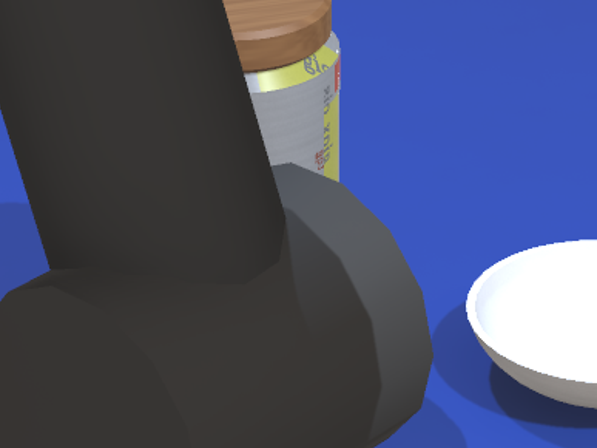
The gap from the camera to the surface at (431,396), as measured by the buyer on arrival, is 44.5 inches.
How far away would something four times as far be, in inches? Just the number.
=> 178
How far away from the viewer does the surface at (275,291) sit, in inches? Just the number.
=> 36.6
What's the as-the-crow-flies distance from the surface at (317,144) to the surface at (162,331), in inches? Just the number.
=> 7.1
